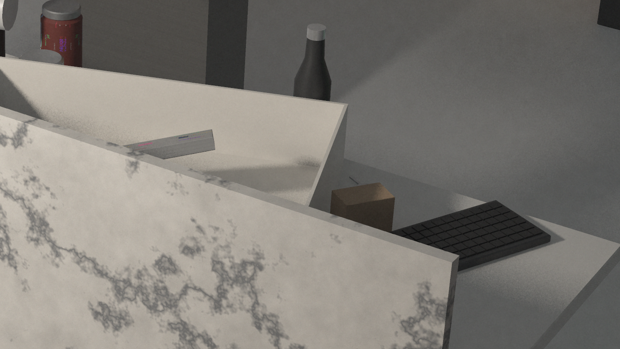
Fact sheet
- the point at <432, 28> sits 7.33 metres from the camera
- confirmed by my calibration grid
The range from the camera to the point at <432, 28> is 7.33 metres.
